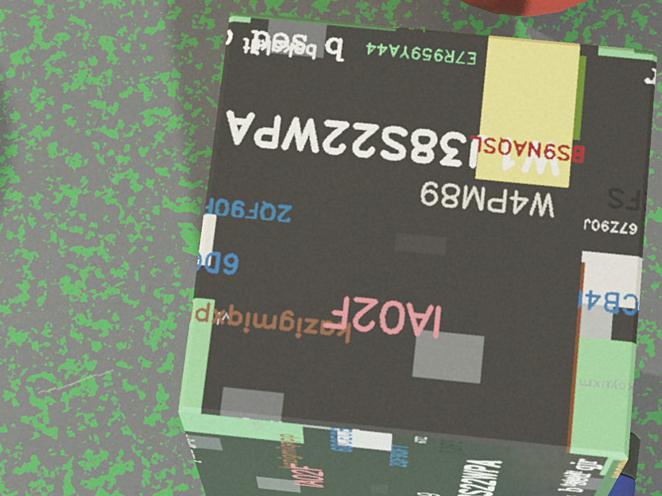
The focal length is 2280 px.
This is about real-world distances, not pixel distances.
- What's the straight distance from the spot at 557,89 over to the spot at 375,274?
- 0.044 meters.
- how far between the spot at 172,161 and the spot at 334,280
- 0.226 meters.
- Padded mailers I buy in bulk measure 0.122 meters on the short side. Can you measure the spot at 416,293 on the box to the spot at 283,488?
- 0.065 meters.
